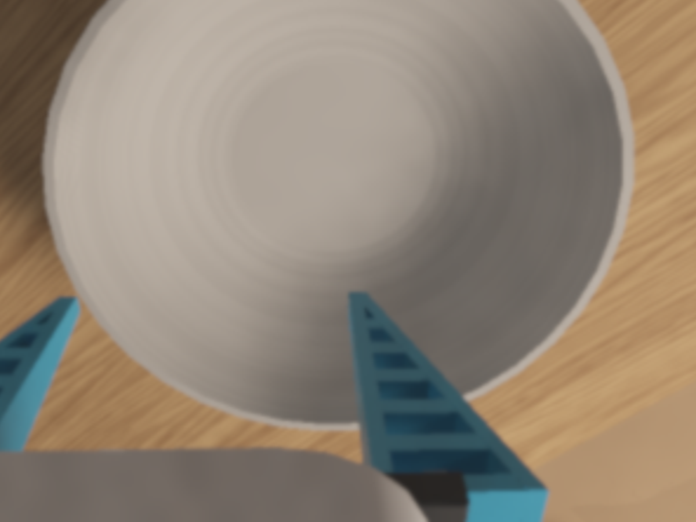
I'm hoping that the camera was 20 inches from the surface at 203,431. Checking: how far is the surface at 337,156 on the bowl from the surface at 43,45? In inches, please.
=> 4.1 inches
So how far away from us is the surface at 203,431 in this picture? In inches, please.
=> 11.9 inches
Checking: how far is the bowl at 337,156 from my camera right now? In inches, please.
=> 9.1 inches
